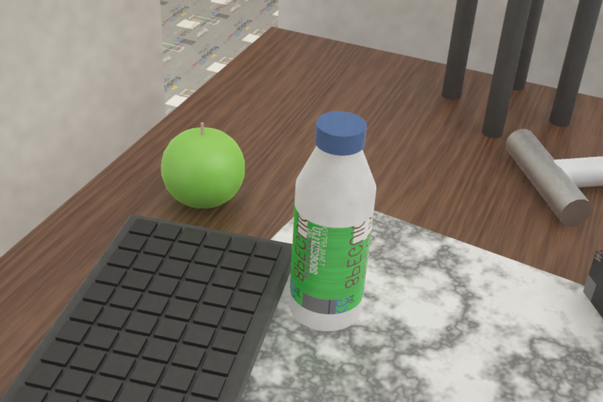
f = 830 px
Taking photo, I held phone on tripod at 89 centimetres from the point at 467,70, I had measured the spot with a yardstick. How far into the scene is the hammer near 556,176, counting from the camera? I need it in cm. 67.5
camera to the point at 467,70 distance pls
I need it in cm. 89
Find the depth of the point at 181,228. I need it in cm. 60.9
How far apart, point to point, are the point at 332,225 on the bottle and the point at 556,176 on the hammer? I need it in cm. 25.8
